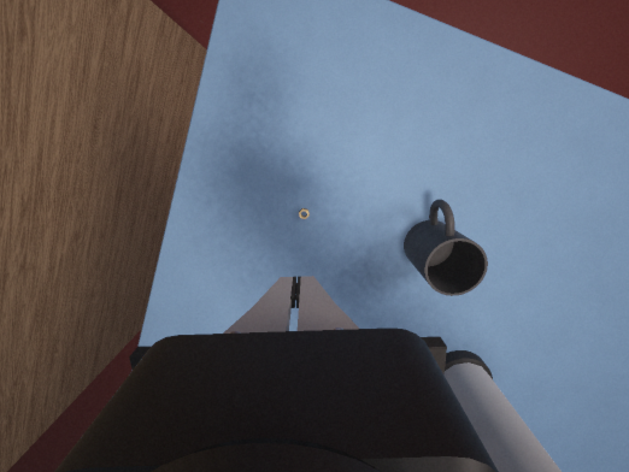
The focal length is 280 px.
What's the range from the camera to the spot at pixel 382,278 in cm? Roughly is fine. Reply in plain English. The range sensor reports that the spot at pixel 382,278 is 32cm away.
Depth: 32cm.
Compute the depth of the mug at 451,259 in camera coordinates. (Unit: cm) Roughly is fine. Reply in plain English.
The depth is 30cm.
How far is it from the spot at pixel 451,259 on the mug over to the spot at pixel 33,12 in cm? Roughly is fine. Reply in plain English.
I get 58cm.
